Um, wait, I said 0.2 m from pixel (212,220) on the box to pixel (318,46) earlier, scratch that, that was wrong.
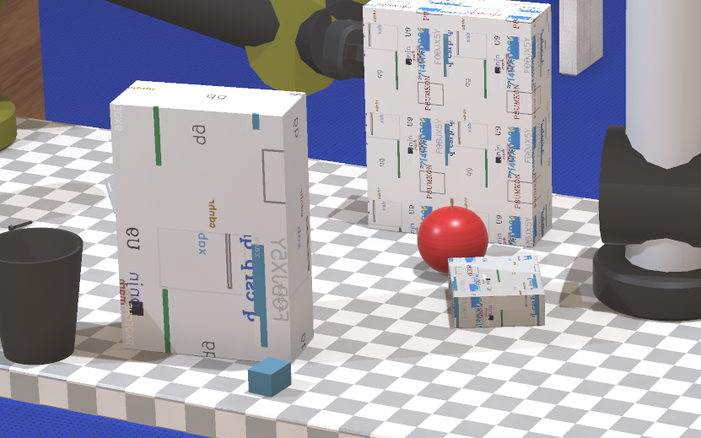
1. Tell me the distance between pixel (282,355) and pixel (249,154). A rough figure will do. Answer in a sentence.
They're about 0.2 m apart.
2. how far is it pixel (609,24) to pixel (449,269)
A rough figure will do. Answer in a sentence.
My estimate is 3.2 m.
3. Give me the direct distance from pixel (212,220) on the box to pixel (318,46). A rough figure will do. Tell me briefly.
About 0.6 m apart.
